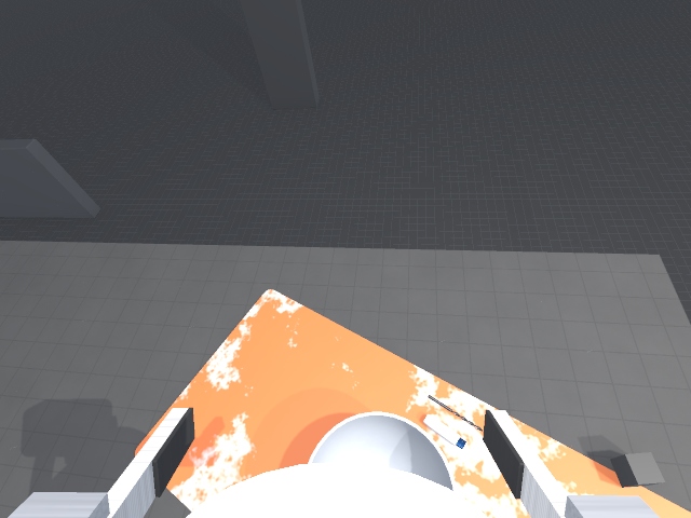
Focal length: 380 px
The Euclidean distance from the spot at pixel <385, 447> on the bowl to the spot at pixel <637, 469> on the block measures 20.8 cm.
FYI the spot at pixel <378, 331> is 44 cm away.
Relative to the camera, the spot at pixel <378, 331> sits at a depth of 44 cm.
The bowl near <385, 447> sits 35.6 cm from the camera.
